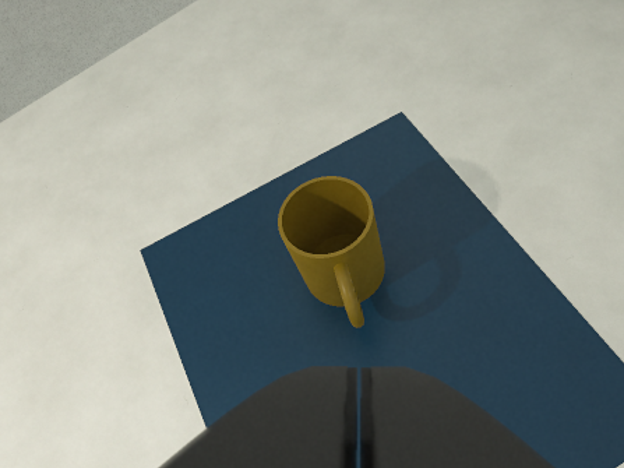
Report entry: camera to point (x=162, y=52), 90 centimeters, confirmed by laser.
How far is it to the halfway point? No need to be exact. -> That comes to 45 centimeters.
